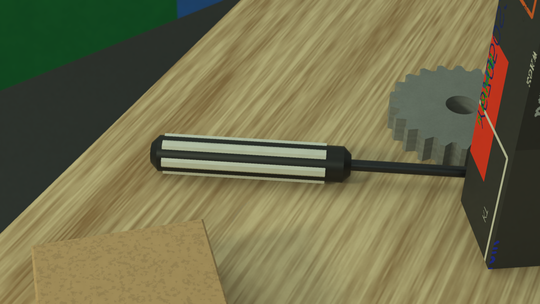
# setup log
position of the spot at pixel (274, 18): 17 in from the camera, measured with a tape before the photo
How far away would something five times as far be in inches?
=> 85 in.
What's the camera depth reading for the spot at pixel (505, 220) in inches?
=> 11.7 in.
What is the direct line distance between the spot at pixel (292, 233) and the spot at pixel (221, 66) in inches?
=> 4.1 in.
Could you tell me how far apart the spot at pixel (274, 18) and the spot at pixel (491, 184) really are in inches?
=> 6.4 in.
